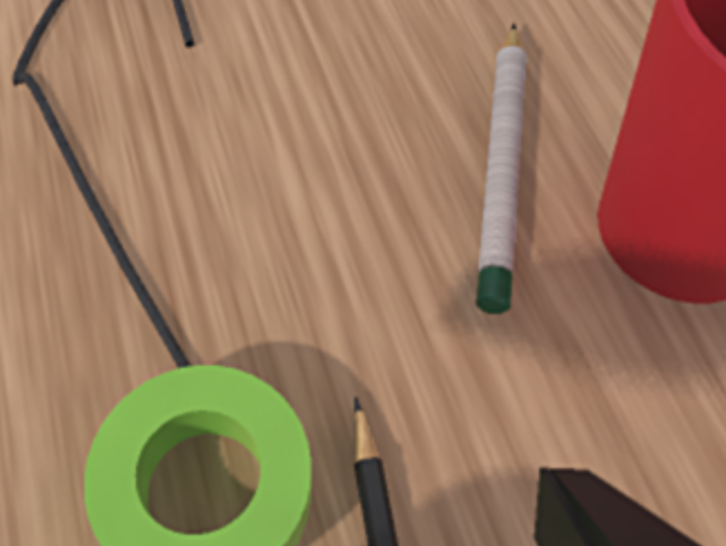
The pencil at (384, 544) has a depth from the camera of 22.3 cm.
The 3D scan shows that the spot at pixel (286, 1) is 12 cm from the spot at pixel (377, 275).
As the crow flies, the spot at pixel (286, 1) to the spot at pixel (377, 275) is 12 cm.
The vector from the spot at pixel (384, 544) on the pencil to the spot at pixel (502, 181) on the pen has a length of 11.4 cm.
